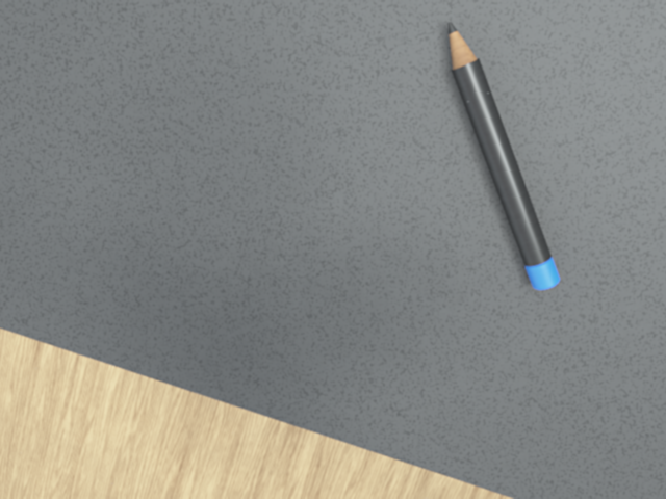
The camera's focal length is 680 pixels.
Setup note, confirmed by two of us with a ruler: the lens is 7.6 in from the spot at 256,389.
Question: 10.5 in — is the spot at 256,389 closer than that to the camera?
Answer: yes

